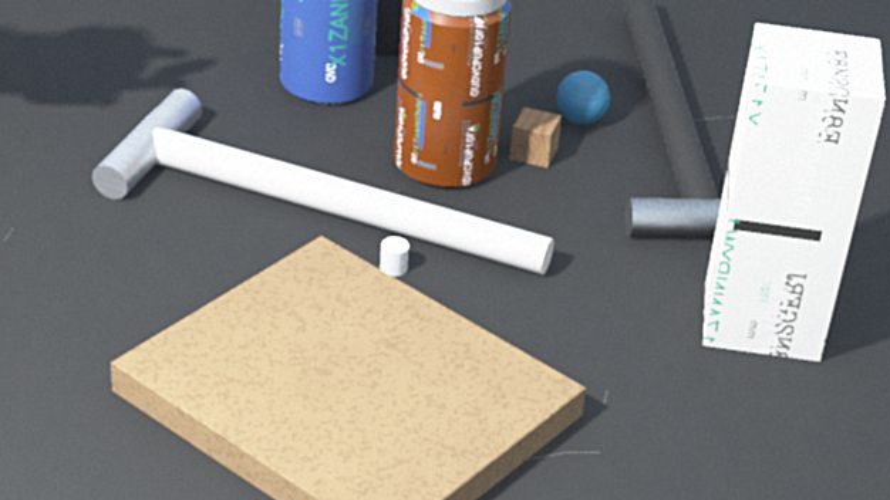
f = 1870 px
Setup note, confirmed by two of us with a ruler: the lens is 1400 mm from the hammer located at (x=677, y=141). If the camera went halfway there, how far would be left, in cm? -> 70cm
